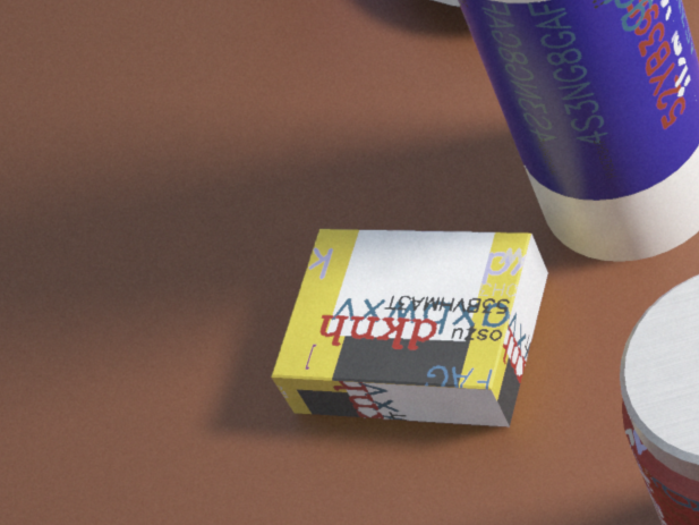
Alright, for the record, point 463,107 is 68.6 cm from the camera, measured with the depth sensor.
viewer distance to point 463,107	68.6 cm
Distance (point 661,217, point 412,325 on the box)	8.6 cm
